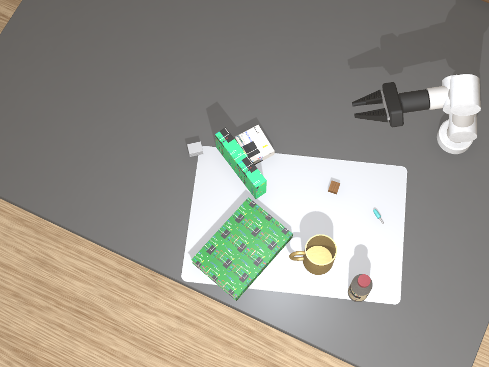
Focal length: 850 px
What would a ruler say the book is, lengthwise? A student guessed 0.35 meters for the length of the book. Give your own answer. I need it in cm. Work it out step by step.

Depth ≈ 213.5 cm
Edge pixels: (213, 281), (270, 215)
Size in pixels = √((270 − 213)² + (281 − 215)²) = 87 px
Physical size = depth × size in pixels / focal length = 213.5 × 87 / 850 = 21.9 cm
